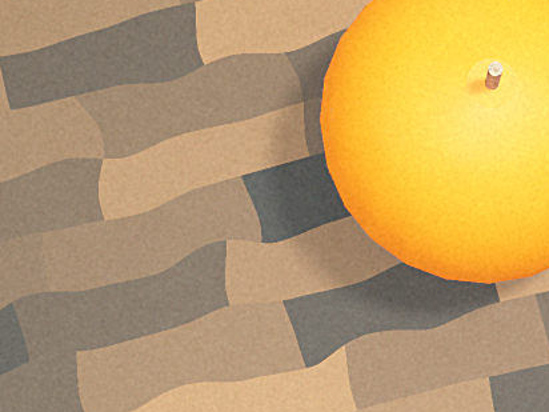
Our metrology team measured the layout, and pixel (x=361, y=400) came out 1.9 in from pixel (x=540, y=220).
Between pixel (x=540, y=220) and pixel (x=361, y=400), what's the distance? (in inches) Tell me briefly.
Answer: Straight line: 1.9 in.
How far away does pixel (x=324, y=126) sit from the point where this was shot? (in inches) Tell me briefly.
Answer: The depth is 9 in.
